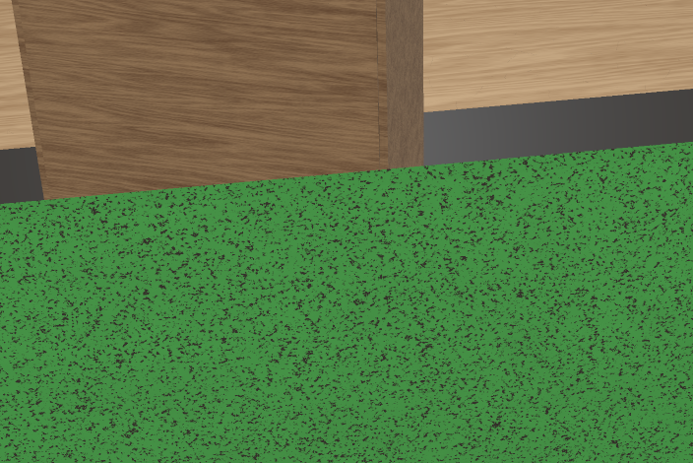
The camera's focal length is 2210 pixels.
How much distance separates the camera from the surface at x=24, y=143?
12.4 feet
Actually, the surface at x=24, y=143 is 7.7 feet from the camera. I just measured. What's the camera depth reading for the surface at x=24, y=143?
7.7 feet
